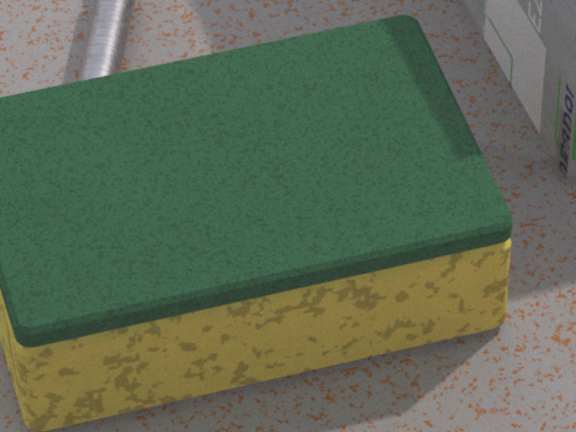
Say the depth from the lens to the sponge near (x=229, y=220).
Around 0.593 meters.
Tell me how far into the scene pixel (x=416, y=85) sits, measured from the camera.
Around 0.62 meters.
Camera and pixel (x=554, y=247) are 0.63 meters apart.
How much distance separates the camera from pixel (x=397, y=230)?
Around 0.588 meters.
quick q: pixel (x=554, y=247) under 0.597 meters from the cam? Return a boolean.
False
